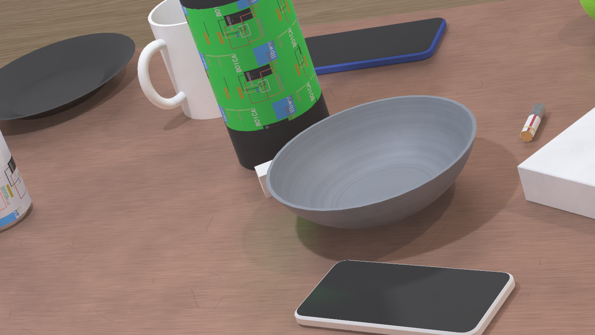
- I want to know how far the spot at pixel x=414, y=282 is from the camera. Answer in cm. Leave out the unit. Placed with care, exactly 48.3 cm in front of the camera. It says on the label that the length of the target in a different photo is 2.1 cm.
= 48.3
